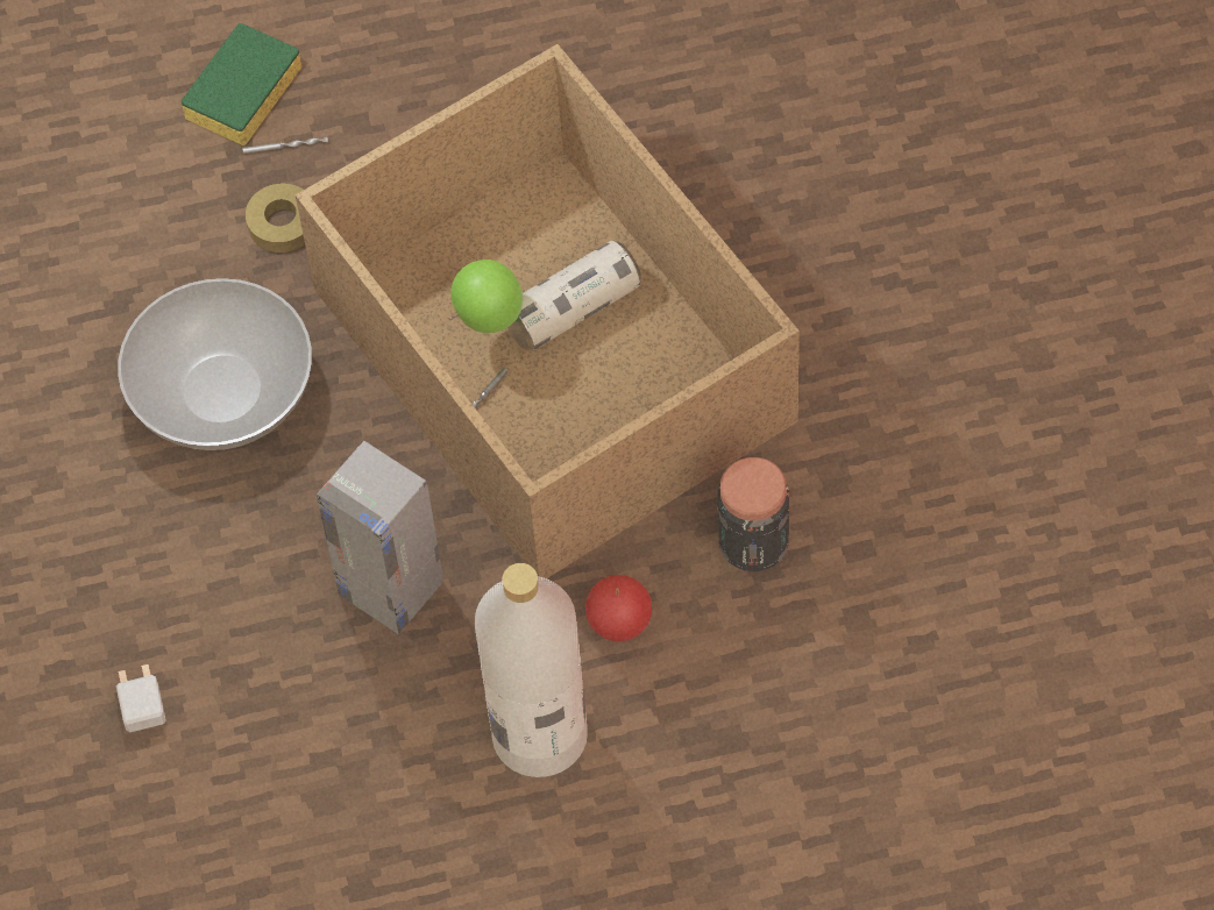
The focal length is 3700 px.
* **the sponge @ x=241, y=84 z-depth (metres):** 3.74
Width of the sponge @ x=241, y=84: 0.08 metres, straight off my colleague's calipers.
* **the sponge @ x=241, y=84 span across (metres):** 0.08
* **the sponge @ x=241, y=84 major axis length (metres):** 0.12
